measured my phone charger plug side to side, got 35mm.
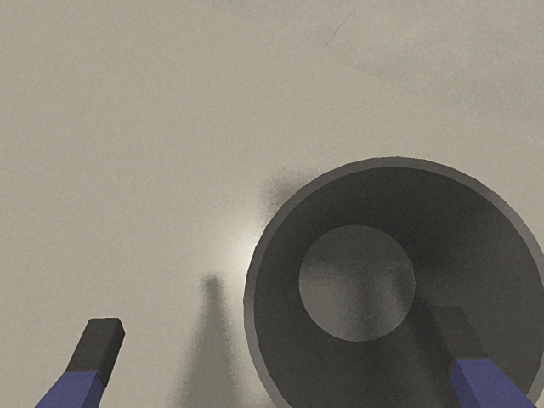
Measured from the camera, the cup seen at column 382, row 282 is 182mm away.
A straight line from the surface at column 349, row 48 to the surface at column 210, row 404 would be 191mm long.
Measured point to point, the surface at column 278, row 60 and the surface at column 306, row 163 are 56mm apart.
